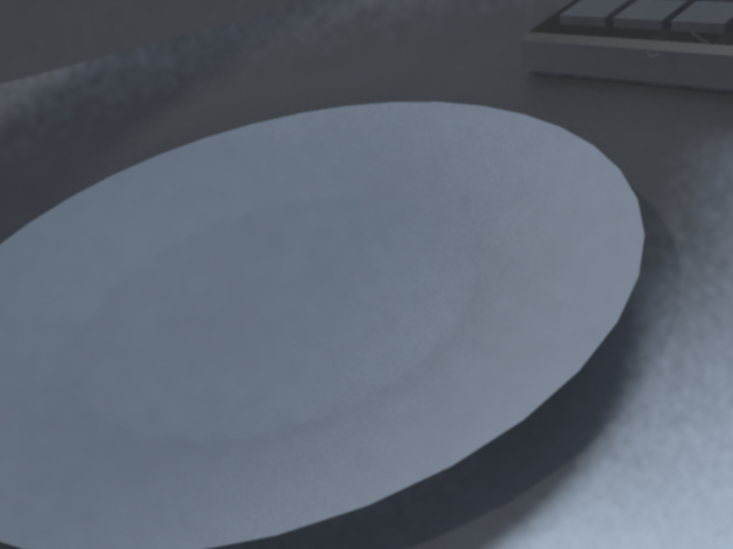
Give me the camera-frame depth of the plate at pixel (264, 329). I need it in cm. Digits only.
21.4
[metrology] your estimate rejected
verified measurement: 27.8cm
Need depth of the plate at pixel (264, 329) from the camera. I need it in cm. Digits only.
27.8
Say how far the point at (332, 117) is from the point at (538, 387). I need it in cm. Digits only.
18.7
